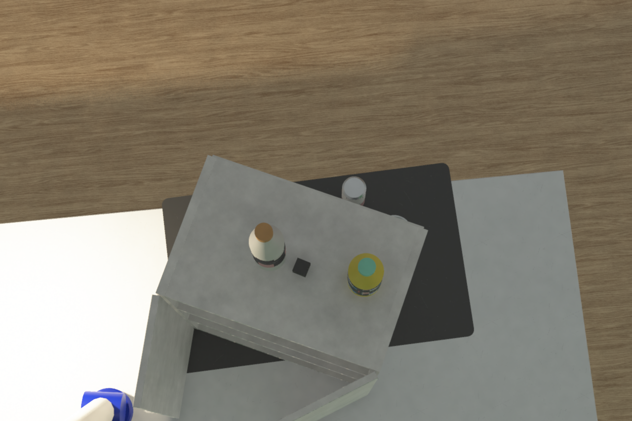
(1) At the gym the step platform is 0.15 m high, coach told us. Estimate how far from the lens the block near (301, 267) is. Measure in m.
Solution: 2.2 m
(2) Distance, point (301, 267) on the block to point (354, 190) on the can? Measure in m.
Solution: 0.5 m
